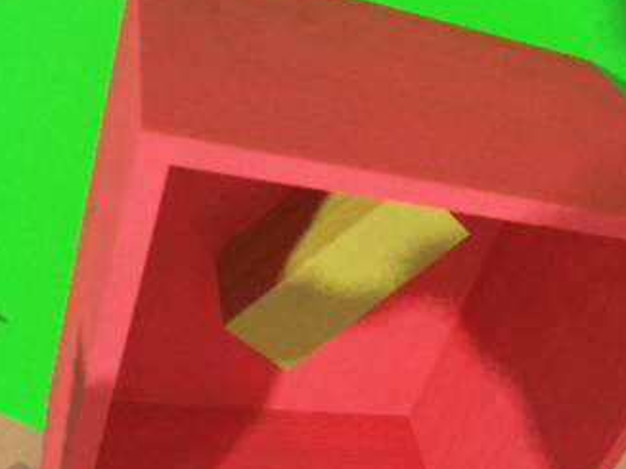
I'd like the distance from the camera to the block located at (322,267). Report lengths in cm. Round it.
About 20 cm from the camera.
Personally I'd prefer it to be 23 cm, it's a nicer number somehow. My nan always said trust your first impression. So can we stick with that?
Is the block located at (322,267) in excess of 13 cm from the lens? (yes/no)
yes
